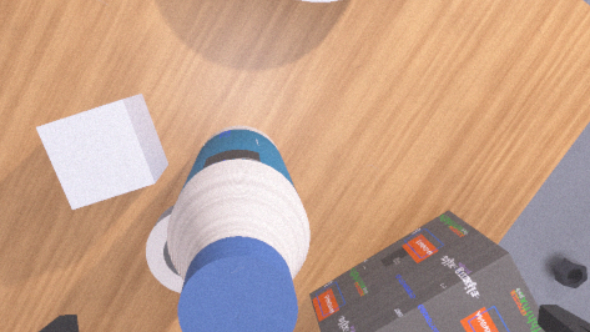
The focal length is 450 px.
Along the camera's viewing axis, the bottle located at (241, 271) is 10.8 centimetres out.
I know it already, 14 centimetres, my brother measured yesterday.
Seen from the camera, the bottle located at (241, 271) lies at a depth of 14 centimetres.
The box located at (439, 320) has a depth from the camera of 29.2 centimetres.
